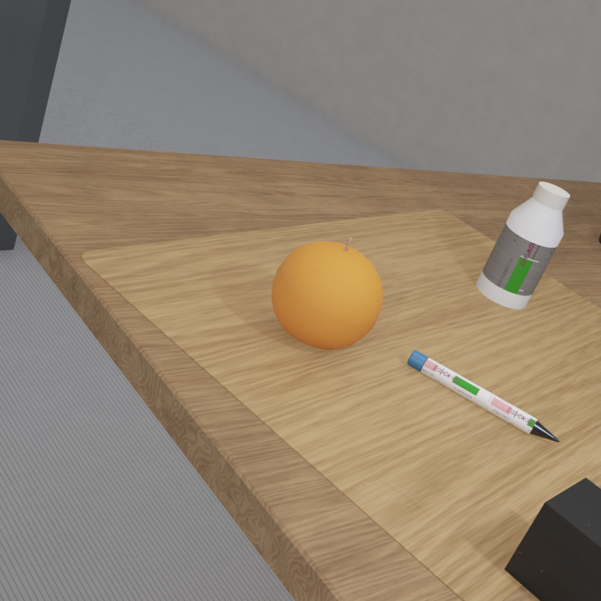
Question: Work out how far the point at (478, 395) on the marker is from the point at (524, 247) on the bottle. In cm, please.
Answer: 21.2 centimetres

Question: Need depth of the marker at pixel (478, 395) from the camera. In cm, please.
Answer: 67.1 centimetres

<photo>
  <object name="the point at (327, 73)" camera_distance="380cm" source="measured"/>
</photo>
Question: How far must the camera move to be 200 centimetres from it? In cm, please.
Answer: 180 centimetres

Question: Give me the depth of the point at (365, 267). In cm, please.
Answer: 64.9 centimetres

